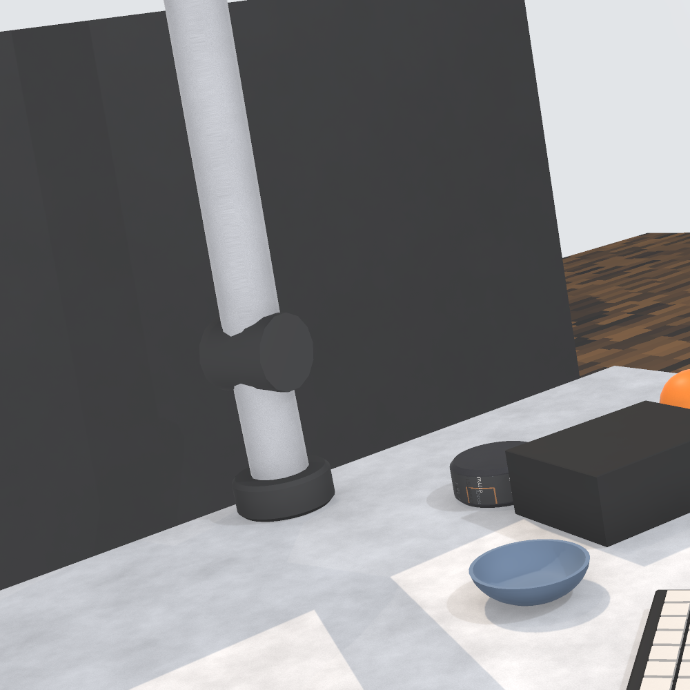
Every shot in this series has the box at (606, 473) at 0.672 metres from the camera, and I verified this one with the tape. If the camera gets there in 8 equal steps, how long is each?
0.084 metres
